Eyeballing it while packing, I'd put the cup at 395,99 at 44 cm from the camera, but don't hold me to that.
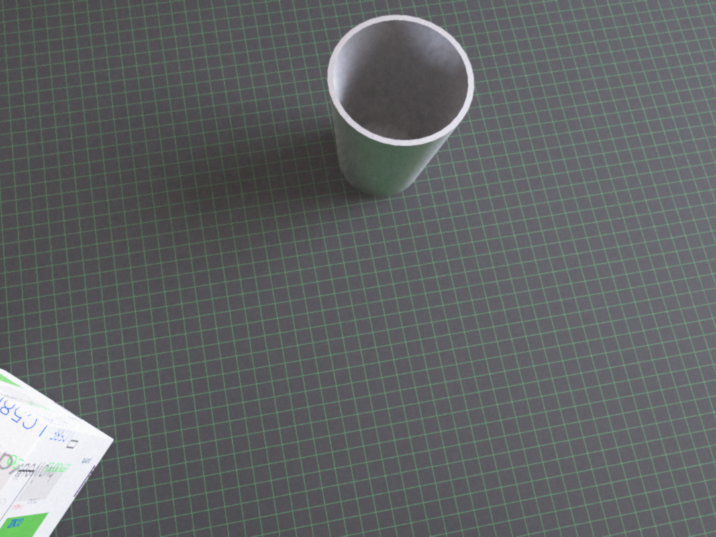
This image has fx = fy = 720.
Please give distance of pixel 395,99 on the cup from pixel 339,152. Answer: 5.1 cm
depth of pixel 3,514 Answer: 30.4 cm
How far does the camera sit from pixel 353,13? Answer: 49.9 cm
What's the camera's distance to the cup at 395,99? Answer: 45 cm
